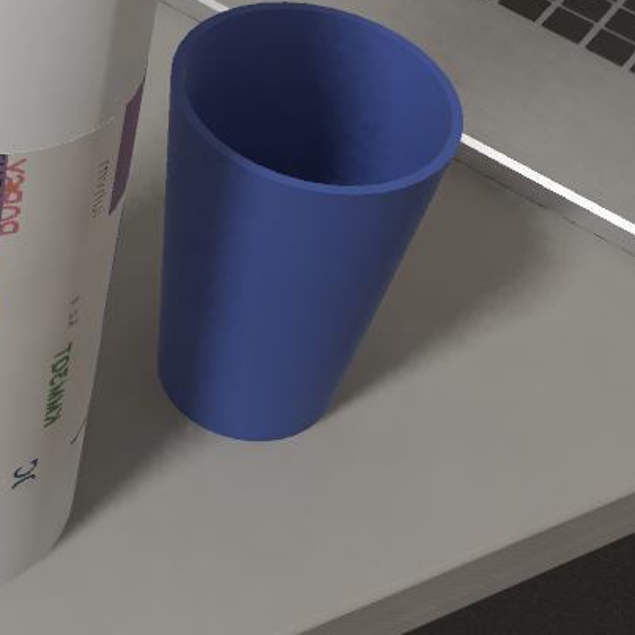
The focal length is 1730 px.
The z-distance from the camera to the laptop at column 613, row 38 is 66.5 cm.
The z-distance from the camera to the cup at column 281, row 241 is 43 cm.
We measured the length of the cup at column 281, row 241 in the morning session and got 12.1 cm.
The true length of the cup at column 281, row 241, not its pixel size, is 12.1 cm.
